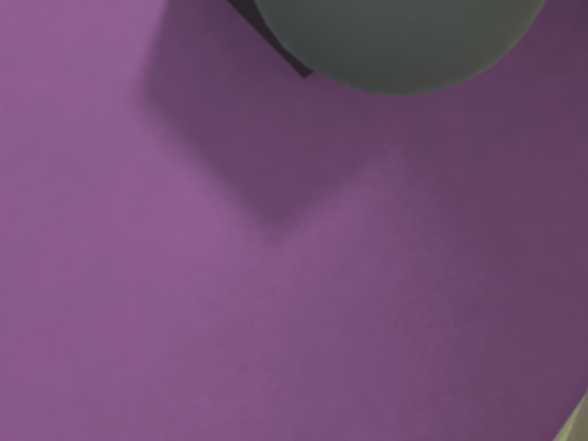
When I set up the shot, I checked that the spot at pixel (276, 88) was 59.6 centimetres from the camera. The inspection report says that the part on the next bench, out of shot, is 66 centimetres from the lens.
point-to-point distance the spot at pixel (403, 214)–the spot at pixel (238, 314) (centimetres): 6.1
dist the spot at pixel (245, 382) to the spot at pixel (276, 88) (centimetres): 10
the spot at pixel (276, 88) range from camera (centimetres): 59.6
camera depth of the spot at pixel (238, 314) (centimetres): 56.3
